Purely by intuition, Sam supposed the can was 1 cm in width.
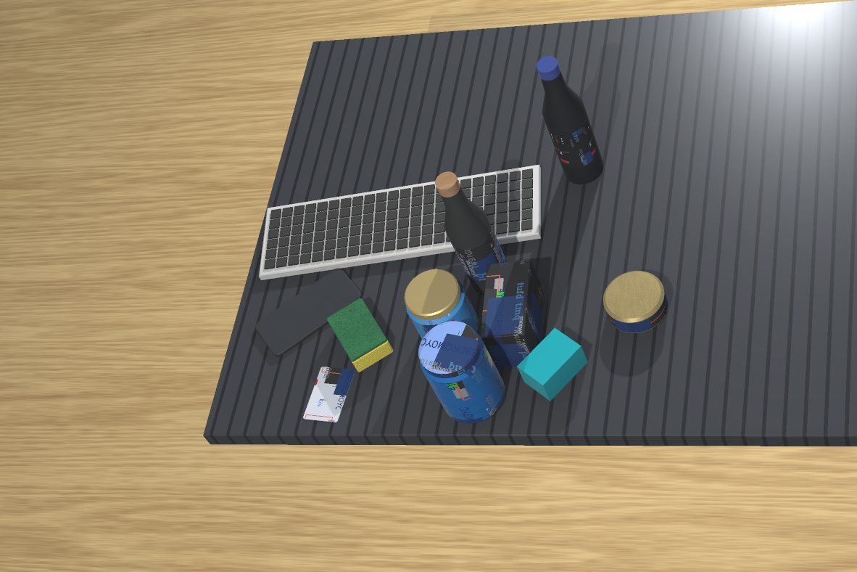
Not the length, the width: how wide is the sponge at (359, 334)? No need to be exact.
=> ~6 cm
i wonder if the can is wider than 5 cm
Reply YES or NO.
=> YES
